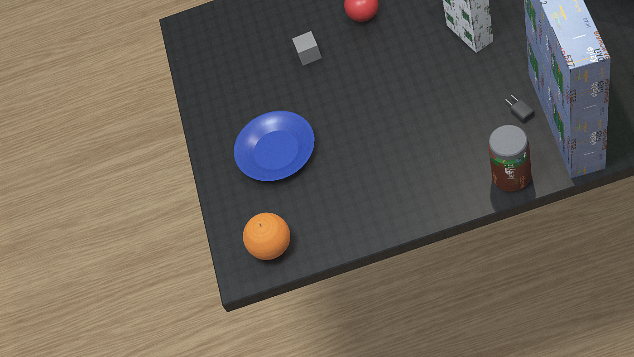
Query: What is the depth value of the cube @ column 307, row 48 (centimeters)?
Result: 181 centimeters
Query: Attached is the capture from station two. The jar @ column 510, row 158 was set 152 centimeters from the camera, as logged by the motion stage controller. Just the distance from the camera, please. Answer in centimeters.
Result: 152 centimeters
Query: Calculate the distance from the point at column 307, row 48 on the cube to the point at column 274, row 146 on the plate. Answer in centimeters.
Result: 20 centimeters
